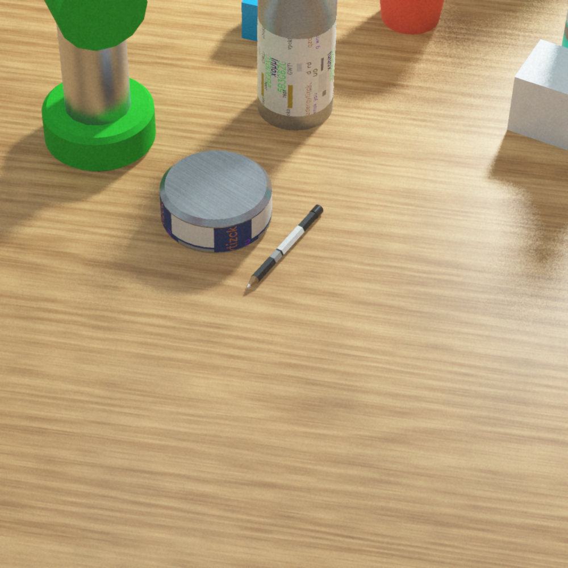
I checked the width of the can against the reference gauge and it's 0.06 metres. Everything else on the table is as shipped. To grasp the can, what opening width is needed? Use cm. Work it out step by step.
Real size ≈ 6.0 cm (as stated)
There's nothing to calculate: the width is 6.0 cm.
